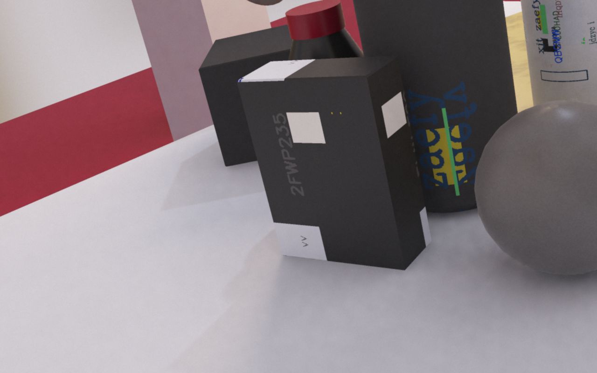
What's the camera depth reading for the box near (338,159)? 378mm
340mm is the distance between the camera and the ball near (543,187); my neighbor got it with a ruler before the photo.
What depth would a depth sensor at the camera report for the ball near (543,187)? 340mm
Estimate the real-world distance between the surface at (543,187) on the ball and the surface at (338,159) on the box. 106mm
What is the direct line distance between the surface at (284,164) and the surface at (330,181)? 28mm
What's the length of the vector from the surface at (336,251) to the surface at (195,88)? 1552mm
